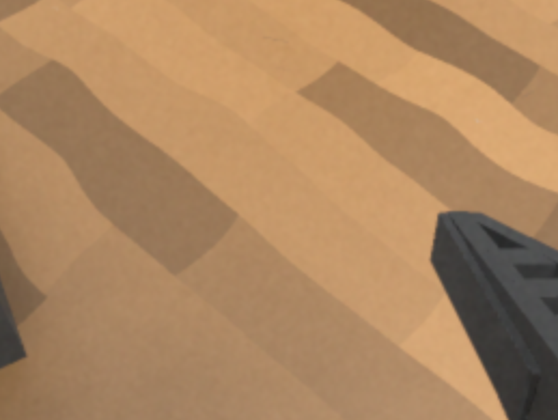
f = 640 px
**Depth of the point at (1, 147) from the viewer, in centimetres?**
21.8 centimetres

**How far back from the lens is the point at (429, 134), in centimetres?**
24.9 centimetres

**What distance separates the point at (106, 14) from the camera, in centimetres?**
26.1 centimetres

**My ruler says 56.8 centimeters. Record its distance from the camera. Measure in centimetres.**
56.8 centimetres

